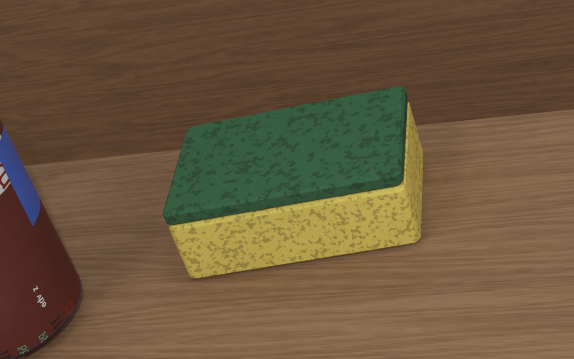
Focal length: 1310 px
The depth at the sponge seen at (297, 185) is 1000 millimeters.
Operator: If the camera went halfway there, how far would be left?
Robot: That comes to 500 millimeters.
